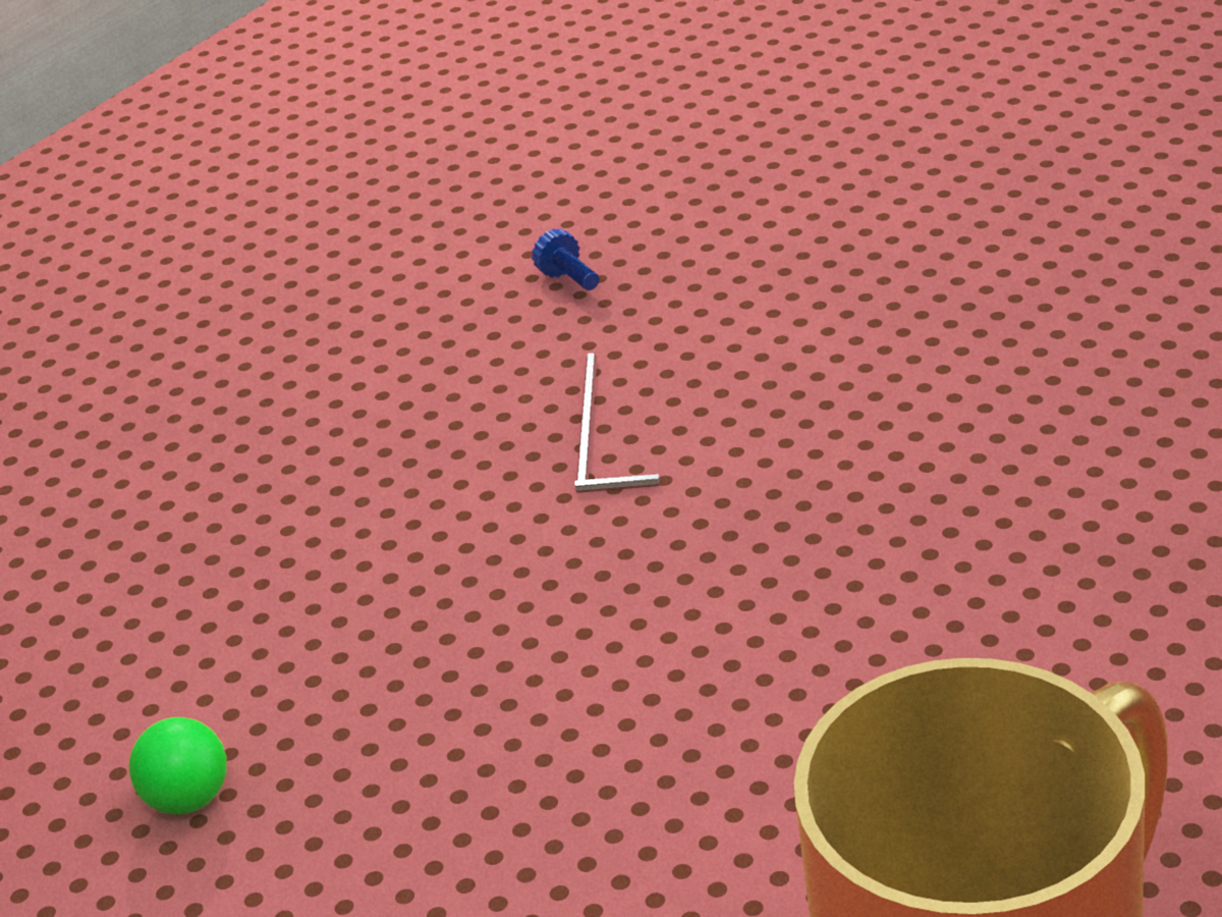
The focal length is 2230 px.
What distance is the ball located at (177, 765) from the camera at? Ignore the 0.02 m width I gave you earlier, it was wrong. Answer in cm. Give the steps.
Physical size ~ 2.9 cm
Opposite edges: (129, 765), (226, 765)
Apparent size = 226 - 129 = 97 px
Depth = focal length * physical size / apparent size = 2230 * 2.9 / 97 = 66.7 cm
